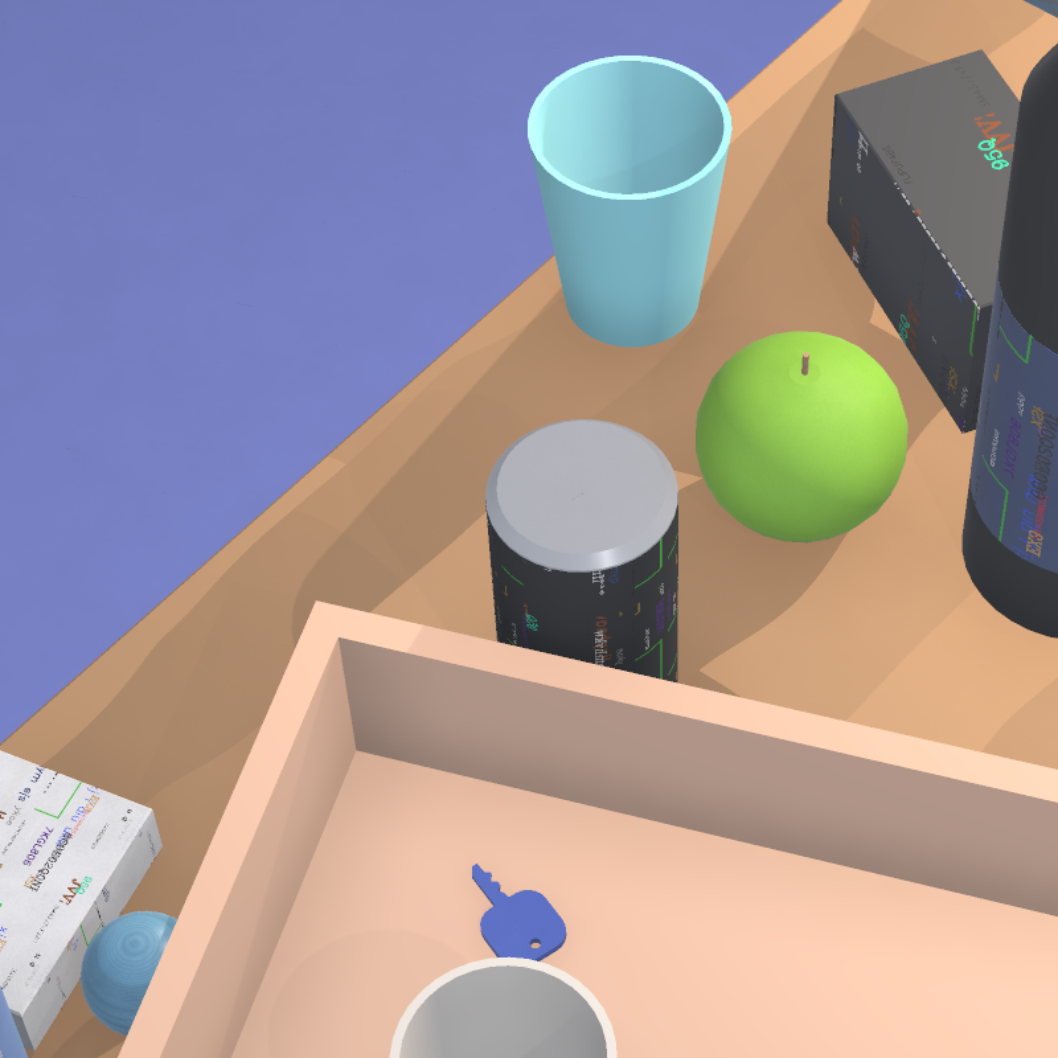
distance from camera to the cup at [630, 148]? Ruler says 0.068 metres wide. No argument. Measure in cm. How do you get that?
Actual span ≈ 6.8 cm (as stated)
Endpoints: (539, 183), (714, 216)
Span in the image = sqrt((714 - 539)^2 + (216 - 183)^2) = 178 px
Focal length ≈ 2860 px
Depth = focal length * actual span / span in the image = 2860 * 6.8 / 178 = 109.3 cm
